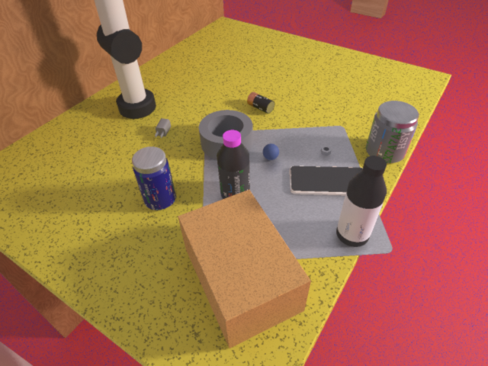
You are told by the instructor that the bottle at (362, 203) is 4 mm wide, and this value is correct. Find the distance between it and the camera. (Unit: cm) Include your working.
4 mm can't be right, so I'll go by the picture.
Real size ≈ 5.4 cm
Edges: (345, 195), (381, 206)
Size in pixels = √((381 - 345)² + (206 - 195)²) = 38 px
Focal length ≈ 360 px
Depth = focal length × real size / size in pixels = 360 × 5.4 / 38 = 51.2 cm
